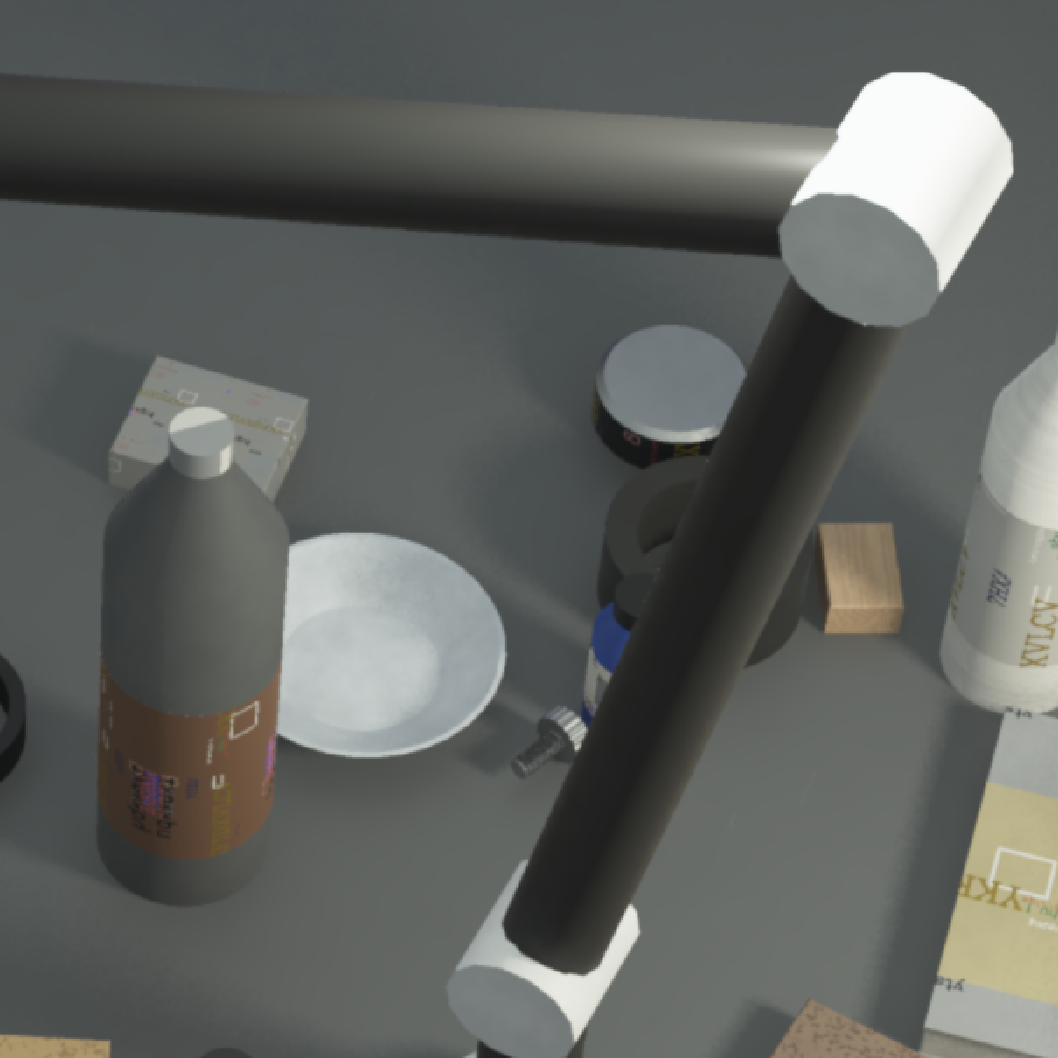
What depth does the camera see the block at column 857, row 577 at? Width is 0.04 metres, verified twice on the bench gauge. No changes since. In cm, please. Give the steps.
True size = 4.0 cm (given)
Opposite edges: (819, 583), (897, 572)
Size in the image = √((897 - 819)² + (583 - 572)²) = 79 px
Focal length ≈ 5310 px
Distance from the camera = focal length × true size / size in the image = 5310 × 4.0 / 79 = 268.9 cm
